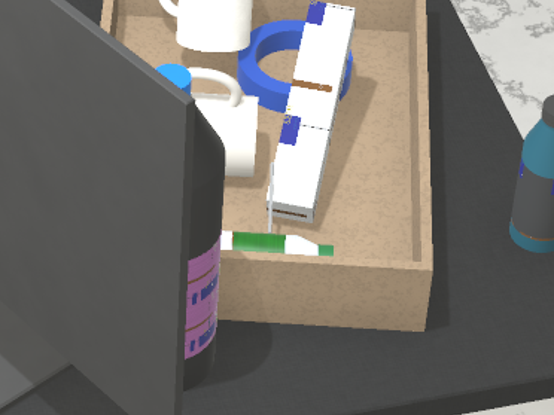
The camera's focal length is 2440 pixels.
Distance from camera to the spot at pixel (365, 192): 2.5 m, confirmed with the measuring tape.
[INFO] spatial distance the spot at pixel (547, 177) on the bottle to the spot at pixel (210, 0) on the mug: 0.41 m
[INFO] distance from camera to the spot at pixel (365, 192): 2.5 m
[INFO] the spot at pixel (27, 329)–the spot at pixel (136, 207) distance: 0.41 m
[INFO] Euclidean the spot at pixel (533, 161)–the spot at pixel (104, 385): 0.51 m
